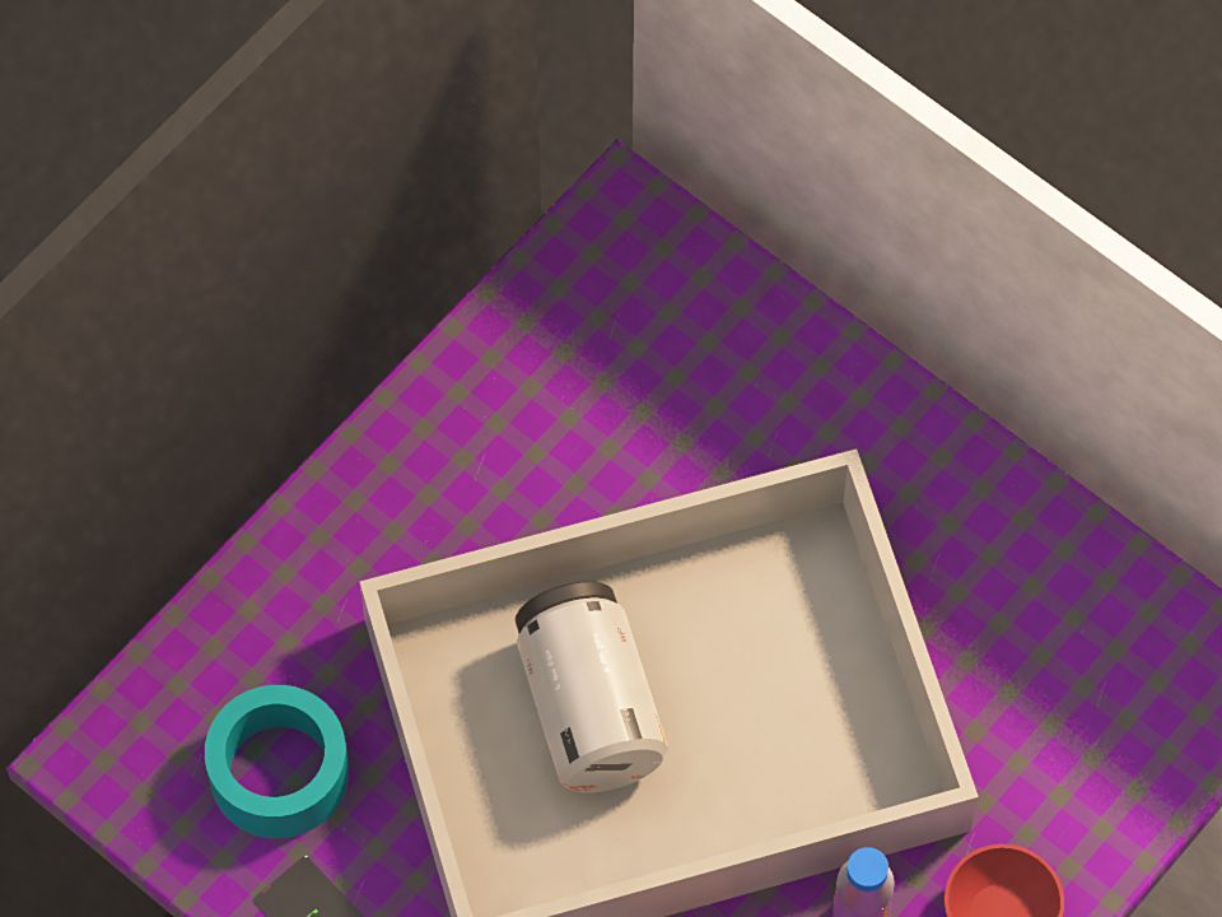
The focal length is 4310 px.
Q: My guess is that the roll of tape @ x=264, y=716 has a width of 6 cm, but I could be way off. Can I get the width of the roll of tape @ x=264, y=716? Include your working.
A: Distance from the camera ≈ 327.1 cm
Endpoints: (208, 773), (345, 750)
Size in the image = √((345 - 208)² + (773 - 750)²) = 139 px
Actual size = distance from the camera × size in the image / focal length = 327.1 × 139 / 4310 = 10.5 cm
